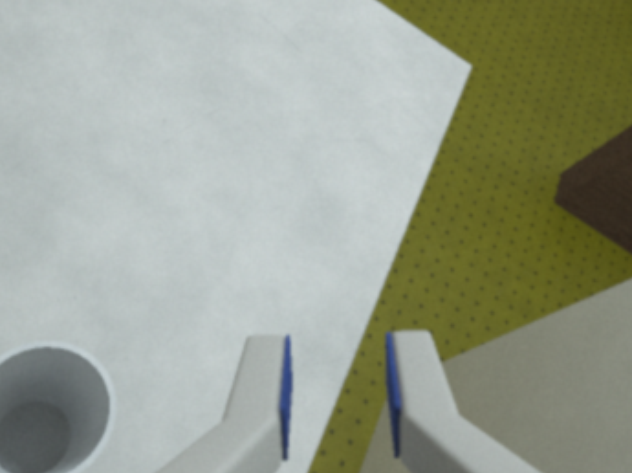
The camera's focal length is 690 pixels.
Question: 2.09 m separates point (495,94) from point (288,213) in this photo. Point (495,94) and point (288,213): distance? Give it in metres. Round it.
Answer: 2.09

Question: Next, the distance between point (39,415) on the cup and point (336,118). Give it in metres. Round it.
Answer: 0.45

